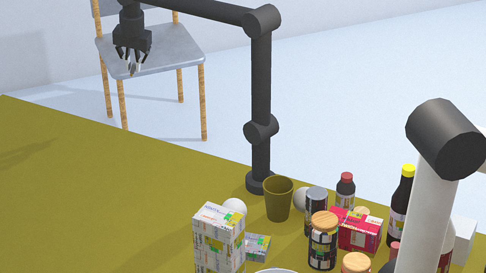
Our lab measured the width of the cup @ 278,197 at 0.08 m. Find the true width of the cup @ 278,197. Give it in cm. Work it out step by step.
Physical size ≈ 8.0 cm (given)
Answer: 8.0 cm
